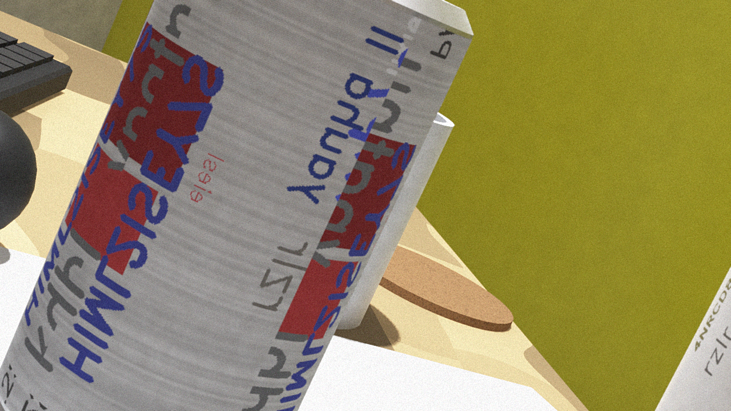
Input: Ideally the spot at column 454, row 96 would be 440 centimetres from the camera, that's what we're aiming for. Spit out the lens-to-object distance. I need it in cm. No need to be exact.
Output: Around 363 centimetres.
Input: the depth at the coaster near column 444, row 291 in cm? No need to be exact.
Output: Around 57 centimetres.
